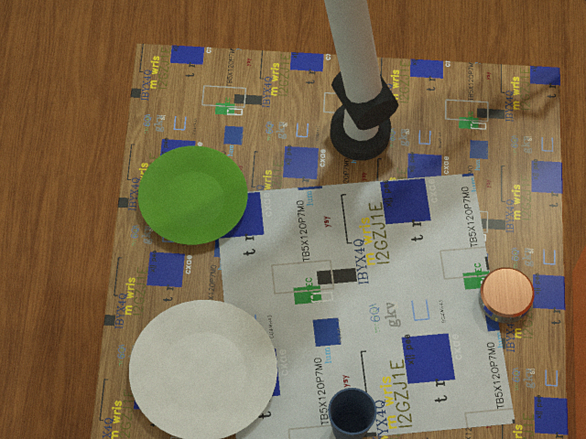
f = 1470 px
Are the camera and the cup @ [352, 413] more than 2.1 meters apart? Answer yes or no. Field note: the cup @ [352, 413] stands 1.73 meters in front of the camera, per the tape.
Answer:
No
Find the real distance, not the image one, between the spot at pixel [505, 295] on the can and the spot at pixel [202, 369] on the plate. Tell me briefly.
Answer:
0.37 meters
